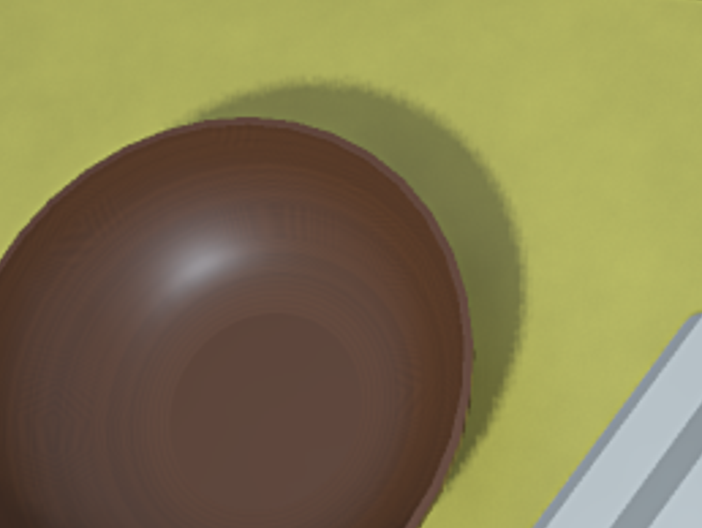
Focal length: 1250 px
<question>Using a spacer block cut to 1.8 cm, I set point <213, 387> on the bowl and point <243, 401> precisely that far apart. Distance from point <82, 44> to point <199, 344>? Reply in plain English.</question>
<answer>Straight line: 20 cm.</answer>
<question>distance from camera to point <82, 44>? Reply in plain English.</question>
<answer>It's 73.4 cm away.</answer>
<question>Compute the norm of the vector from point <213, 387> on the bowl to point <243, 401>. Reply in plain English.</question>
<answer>From what you told me, 1.8 cm.</answer>
